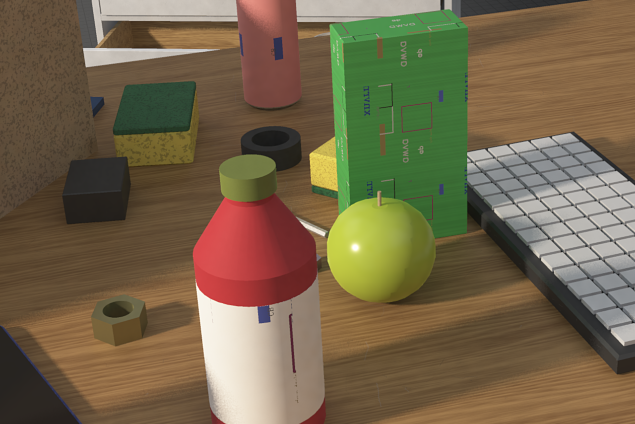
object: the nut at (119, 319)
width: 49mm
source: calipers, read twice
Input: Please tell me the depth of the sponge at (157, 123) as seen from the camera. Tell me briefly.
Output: The sponge at (157, 123) is at a depth of 1442mm.
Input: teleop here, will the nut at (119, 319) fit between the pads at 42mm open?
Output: no
